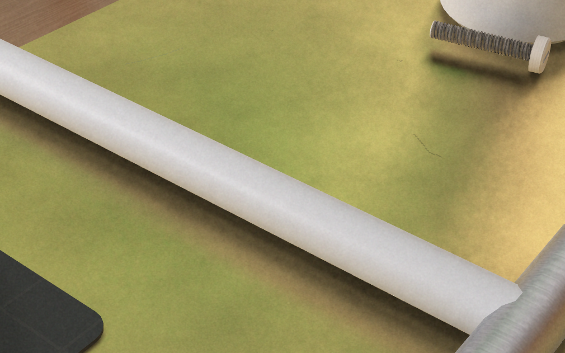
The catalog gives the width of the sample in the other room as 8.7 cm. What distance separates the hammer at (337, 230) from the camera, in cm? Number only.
40.5
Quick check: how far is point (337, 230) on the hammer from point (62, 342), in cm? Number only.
11.2
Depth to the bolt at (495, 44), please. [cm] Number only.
54
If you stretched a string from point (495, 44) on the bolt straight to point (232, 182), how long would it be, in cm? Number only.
18.6
